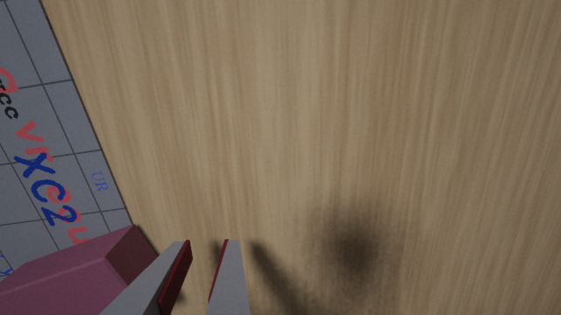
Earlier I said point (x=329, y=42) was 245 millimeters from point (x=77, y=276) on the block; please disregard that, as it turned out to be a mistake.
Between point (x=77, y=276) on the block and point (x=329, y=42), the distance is 150 millimeters.
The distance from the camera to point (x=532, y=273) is 149 millimeters.
